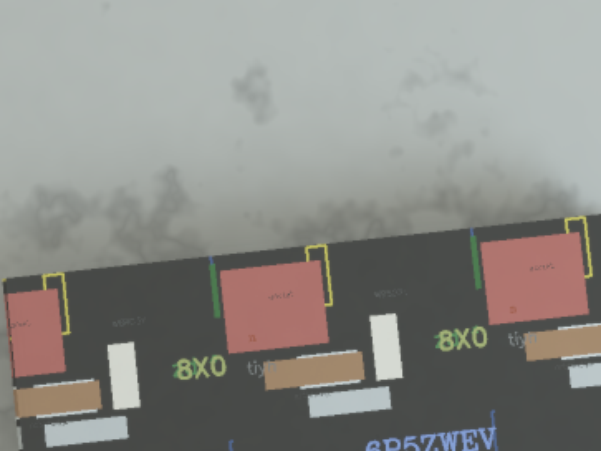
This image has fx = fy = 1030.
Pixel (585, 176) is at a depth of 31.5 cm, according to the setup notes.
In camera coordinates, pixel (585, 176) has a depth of 31.5 cm.
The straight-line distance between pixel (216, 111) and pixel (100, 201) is 4.5 cm.
